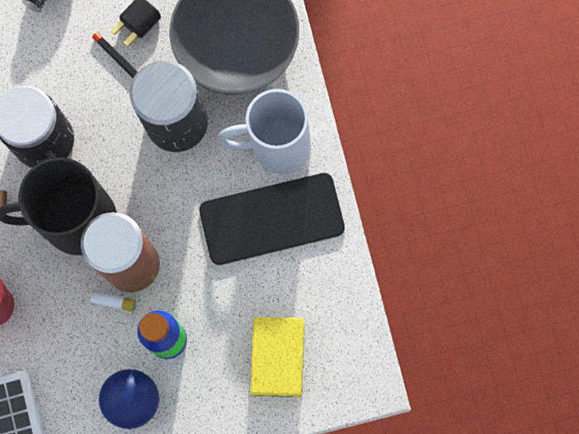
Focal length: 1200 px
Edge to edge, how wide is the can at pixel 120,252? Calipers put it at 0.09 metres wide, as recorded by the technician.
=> 0.09 metres
